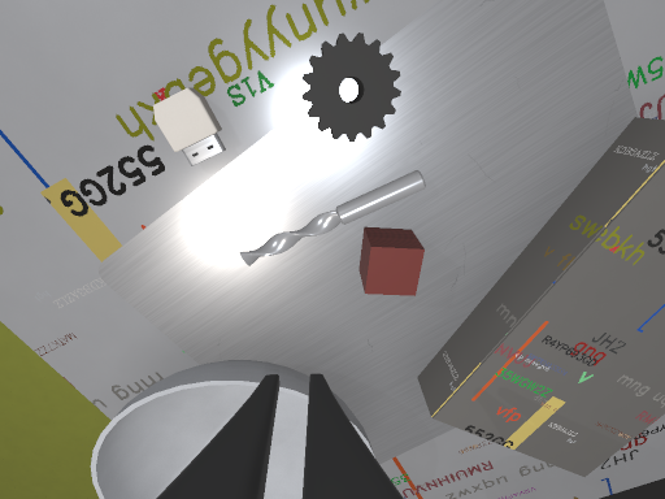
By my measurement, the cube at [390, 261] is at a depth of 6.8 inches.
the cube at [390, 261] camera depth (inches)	6.8
